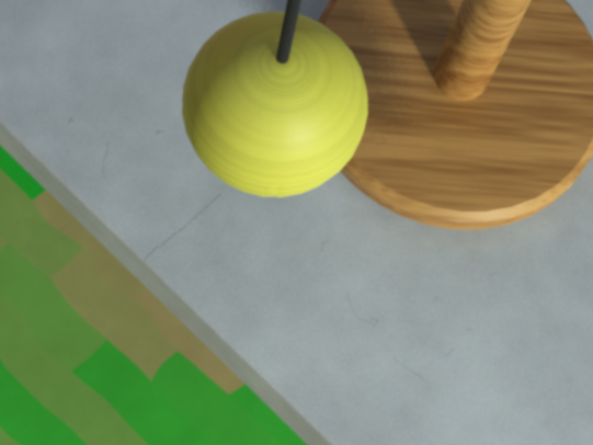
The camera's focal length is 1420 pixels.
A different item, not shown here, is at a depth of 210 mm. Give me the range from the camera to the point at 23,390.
Its depth is about 1321 mm.
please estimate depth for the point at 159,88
The point at 159,88 sits about 534 mm away.
